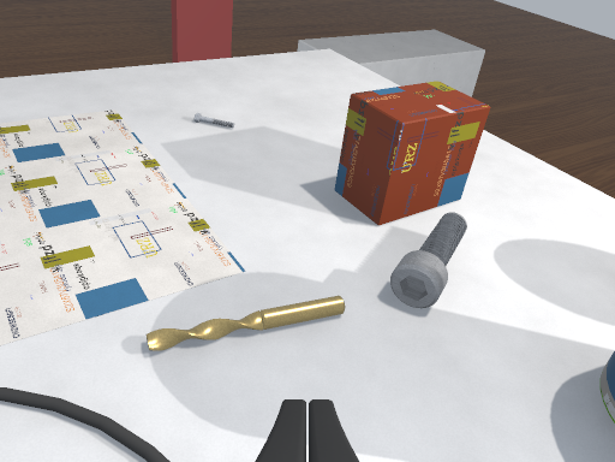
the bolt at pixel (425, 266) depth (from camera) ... 25.3 cm
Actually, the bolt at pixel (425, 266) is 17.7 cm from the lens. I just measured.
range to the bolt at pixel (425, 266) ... 17.7 cm
